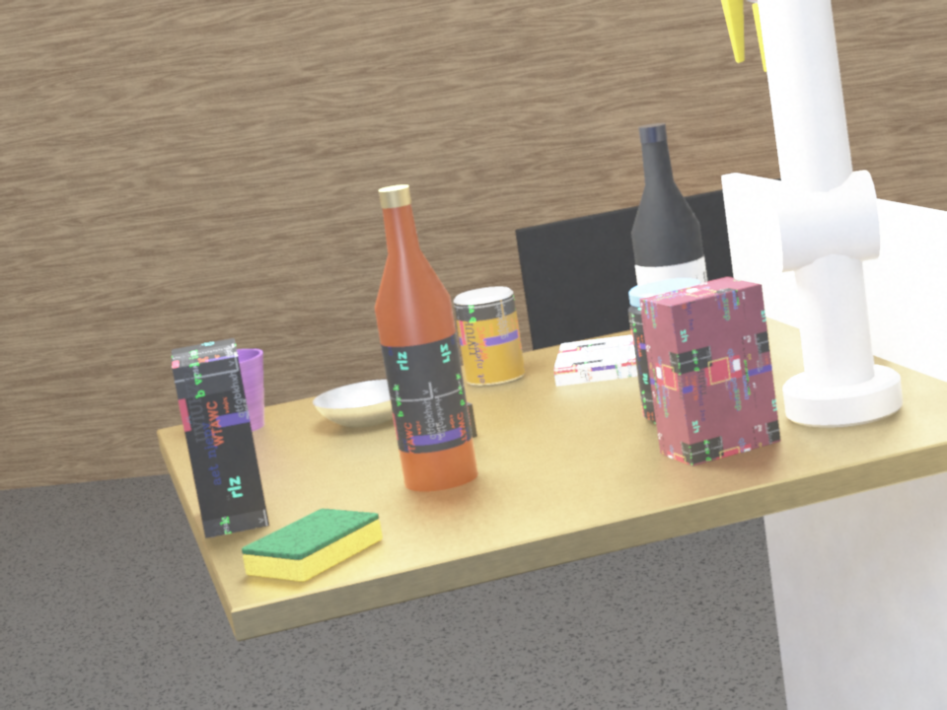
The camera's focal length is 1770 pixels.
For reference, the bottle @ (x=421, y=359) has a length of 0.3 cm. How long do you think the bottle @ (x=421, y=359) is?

0.3 cm can't be right. It looks like about 0.3 metres.

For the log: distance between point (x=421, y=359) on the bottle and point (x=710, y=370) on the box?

0.28 metres

